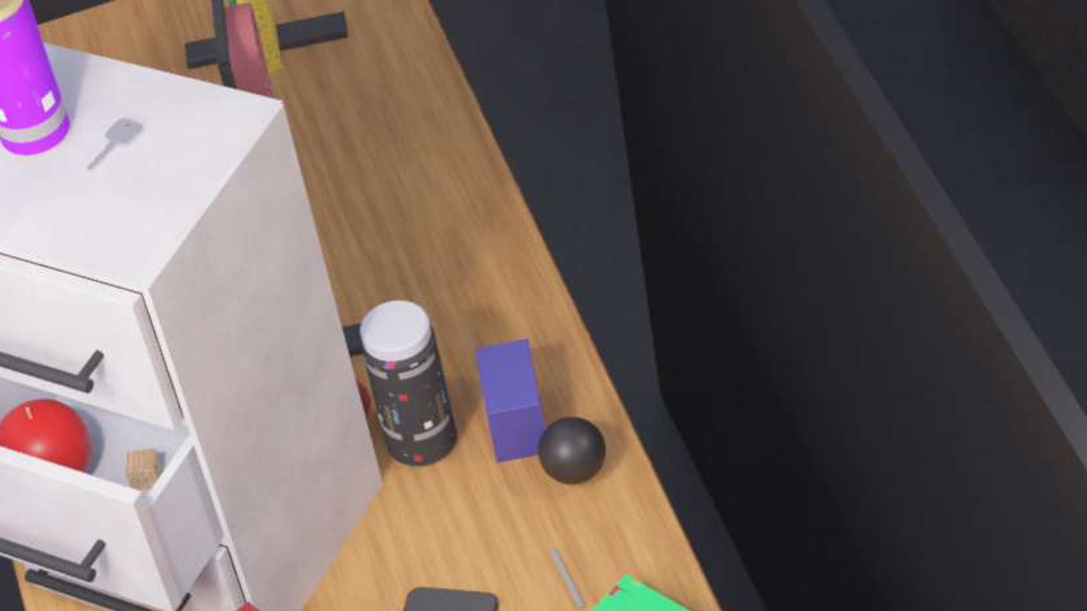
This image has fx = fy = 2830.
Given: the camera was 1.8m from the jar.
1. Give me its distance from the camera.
1.8m
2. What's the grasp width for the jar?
0.05m
